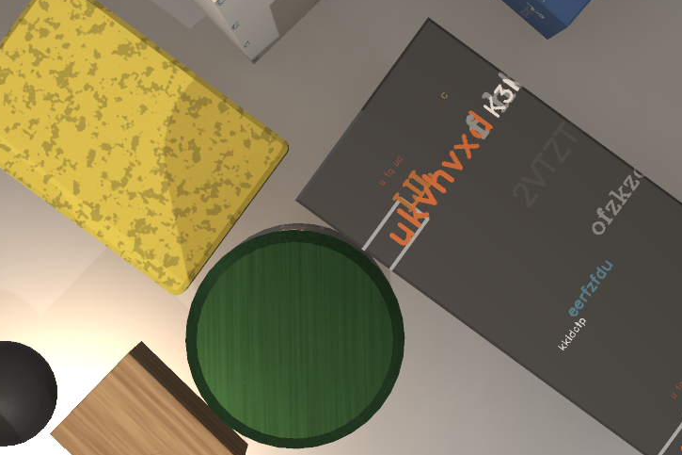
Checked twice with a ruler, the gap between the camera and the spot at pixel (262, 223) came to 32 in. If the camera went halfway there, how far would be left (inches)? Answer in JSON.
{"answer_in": 16}
